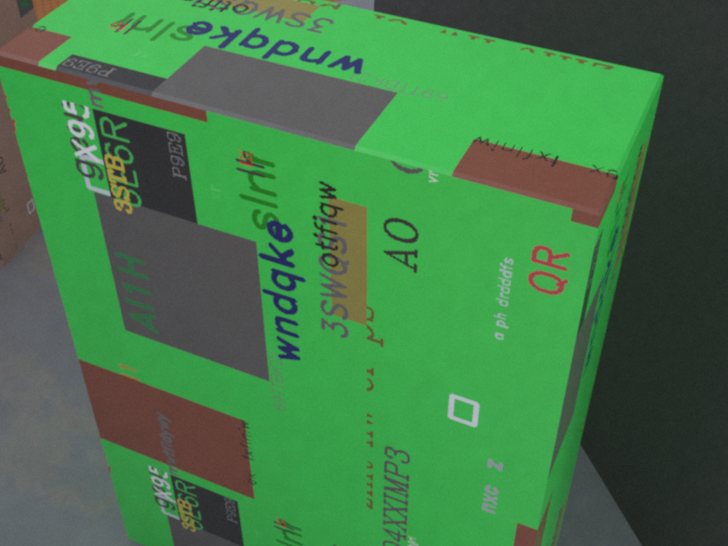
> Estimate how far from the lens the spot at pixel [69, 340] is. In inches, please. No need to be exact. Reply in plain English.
The spot at pixel [69, 340] has a depth from the camera of 18 inches.
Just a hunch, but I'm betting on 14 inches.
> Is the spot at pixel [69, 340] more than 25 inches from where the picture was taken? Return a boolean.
False
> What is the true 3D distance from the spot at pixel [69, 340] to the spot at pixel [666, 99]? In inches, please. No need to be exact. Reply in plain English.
Between the spot at pixel [69, 340] and the spot at pixel [666, 99], the distance is 11 inches.
